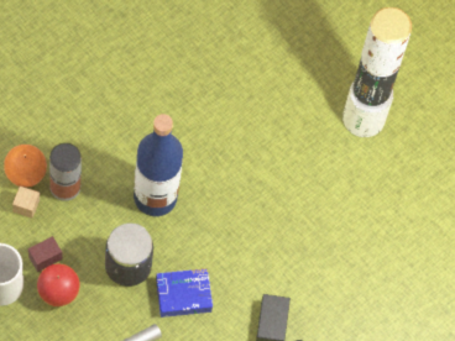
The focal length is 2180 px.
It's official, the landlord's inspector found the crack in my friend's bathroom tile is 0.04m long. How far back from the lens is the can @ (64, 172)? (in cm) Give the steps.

Physical span ≈ 5.2 cm
Opposite edges: (50, 172), (80, 172)
Apparent span = 80 − 50 = 30 px
Depth = focal length × physical span / apparent span = 2180 × 5.2 / 30 = 377.9 cm
